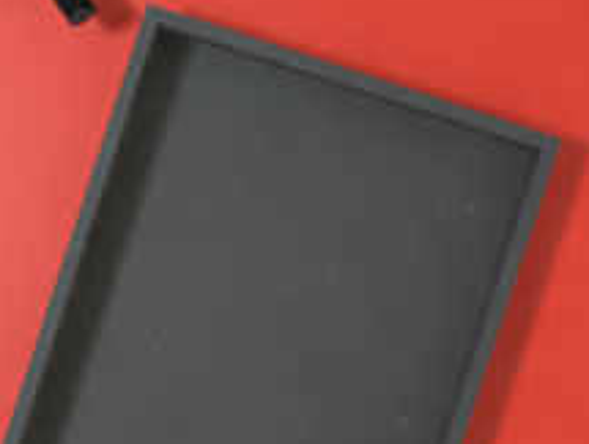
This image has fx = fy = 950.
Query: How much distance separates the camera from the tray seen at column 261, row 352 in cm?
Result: 46.7 cm
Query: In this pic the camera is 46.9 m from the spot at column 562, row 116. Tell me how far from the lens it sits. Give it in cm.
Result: It looks closer to 46.9 cm, so I'd double-check that 46.9 m.
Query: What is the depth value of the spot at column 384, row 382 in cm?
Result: 46.8 cm
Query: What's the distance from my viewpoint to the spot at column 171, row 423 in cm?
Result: 46.7 cm
